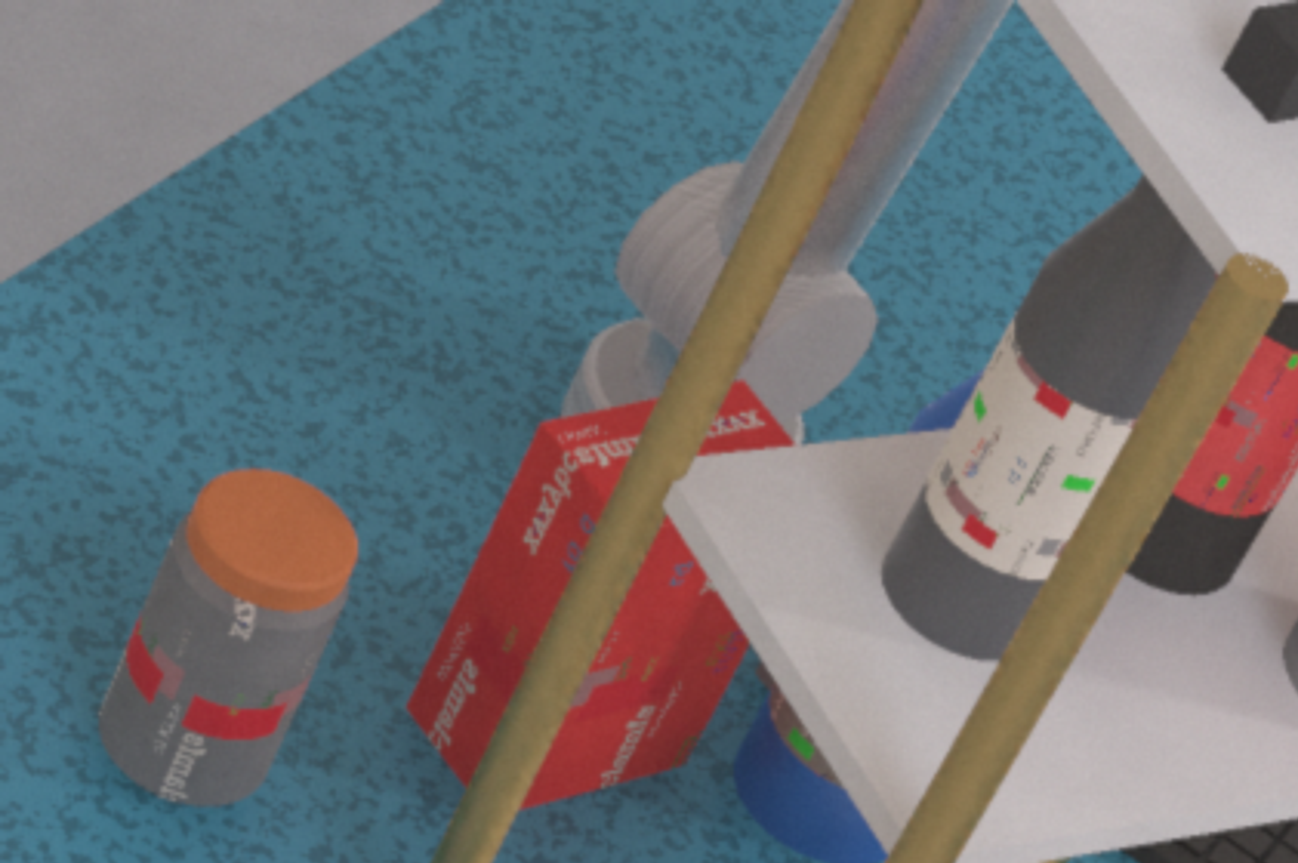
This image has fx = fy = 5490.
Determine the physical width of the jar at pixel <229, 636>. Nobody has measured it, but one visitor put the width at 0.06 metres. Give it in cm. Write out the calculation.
Distance from the camera ≈ 199.7 cm
Opposite edges: (145, 601), (309, 672)
Apparent size = √((309 − 145)² + (672 − 601)²) = 179 px
Physical size = distance from the camera × apparent size / focal length = 199.7 × 179 / 5490 = 6.5 cm
